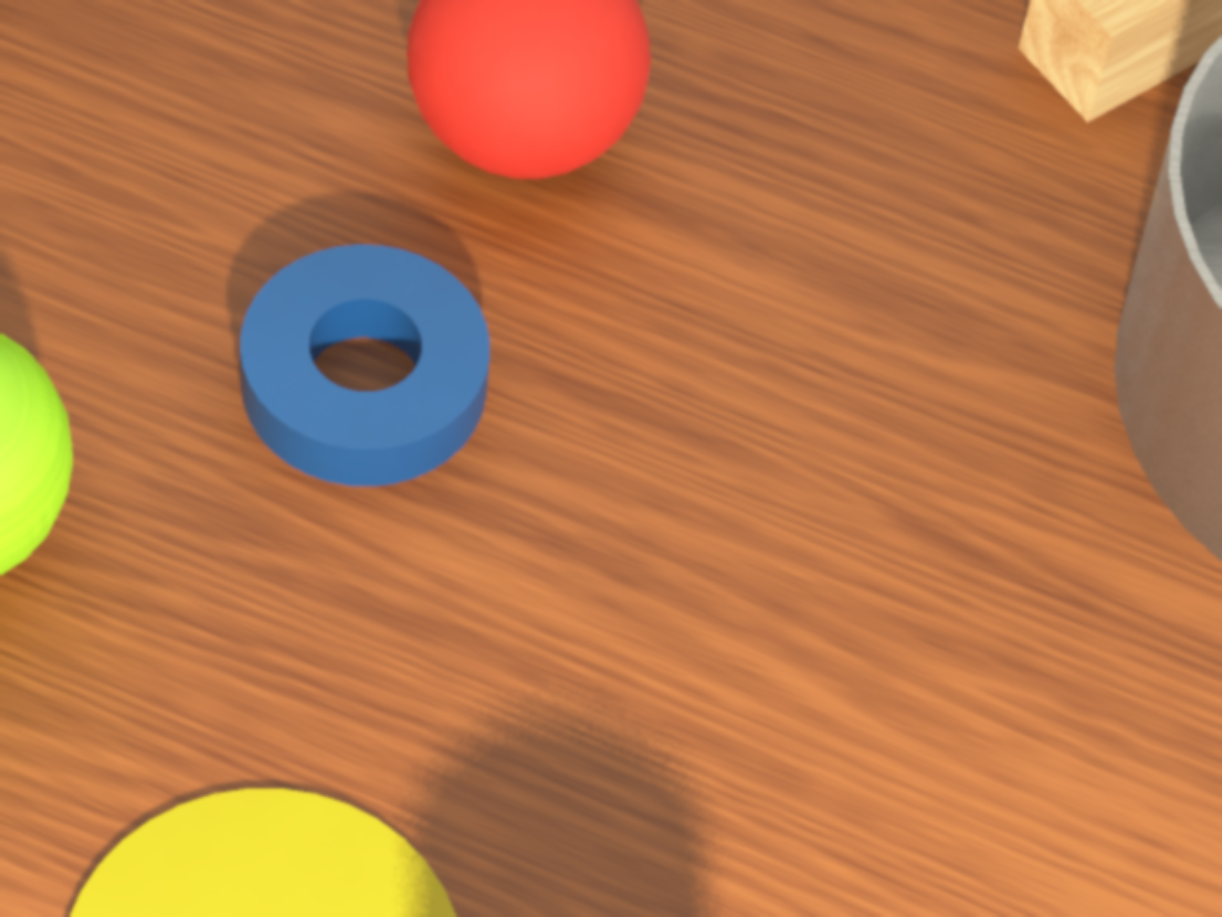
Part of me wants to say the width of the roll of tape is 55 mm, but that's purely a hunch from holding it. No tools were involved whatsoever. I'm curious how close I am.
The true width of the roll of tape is 69 mm.
